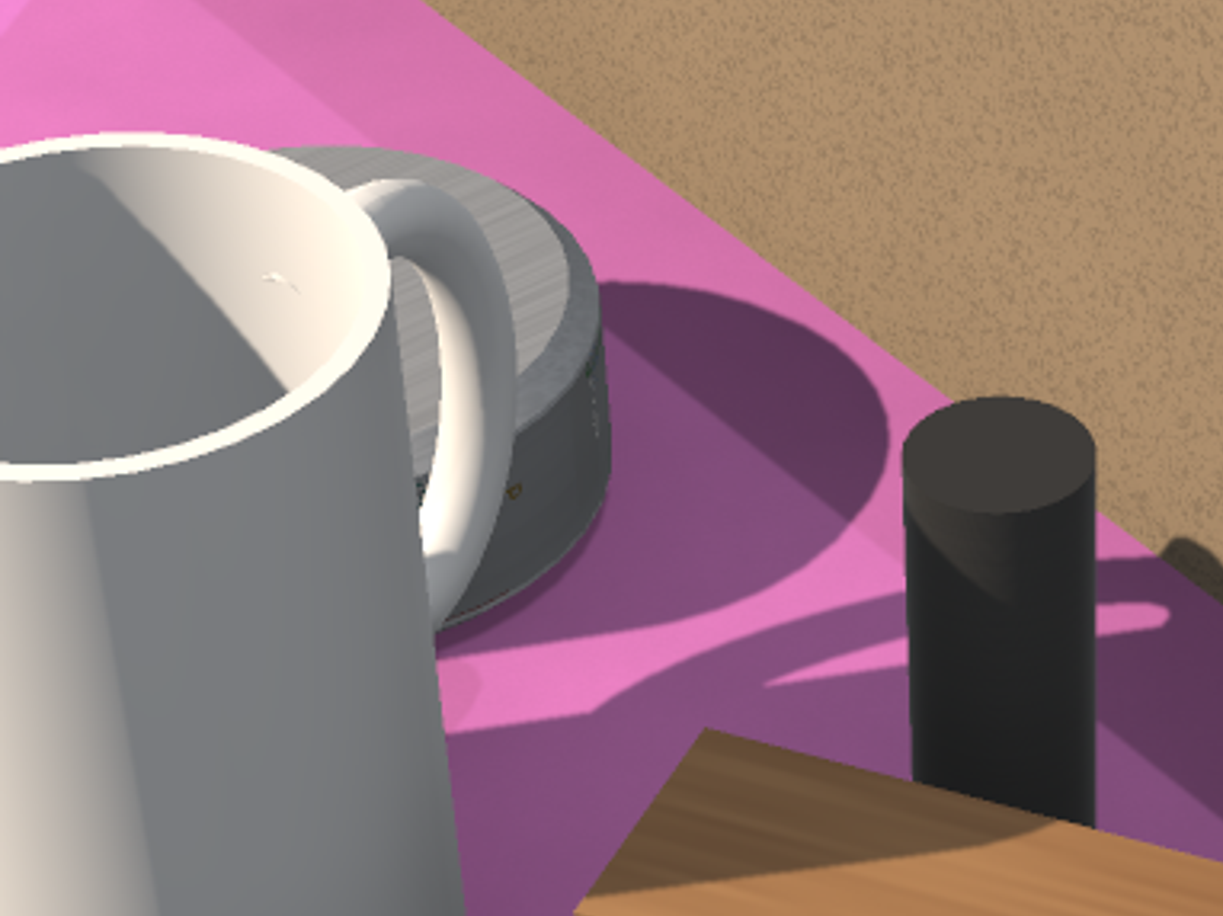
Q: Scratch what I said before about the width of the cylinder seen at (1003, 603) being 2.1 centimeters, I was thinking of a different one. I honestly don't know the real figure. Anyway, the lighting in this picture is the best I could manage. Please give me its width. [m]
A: around 0.024 m
